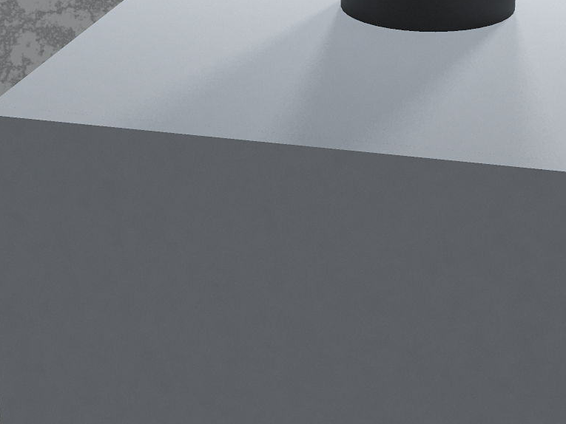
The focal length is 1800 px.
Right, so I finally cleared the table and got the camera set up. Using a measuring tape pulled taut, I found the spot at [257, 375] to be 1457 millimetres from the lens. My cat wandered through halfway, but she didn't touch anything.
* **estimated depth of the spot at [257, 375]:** 1457 millimetres
